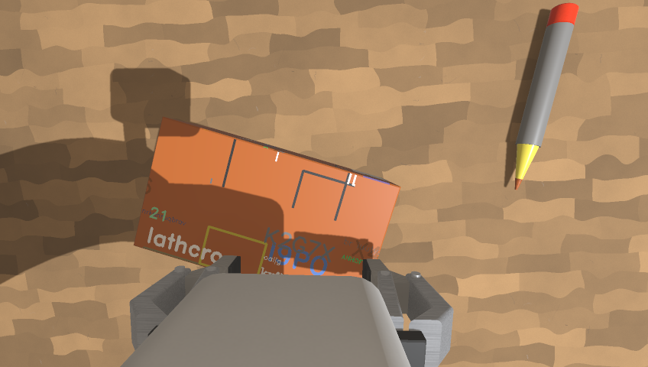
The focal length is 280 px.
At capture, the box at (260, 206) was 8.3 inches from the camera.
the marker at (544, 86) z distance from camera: 10.1 inches
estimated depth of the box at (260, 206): 8.3 inches
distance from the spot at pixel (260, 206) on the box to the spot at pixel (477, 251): 9.1 inches
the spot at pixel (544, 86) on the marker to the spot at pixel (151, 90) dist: 15.1 inches
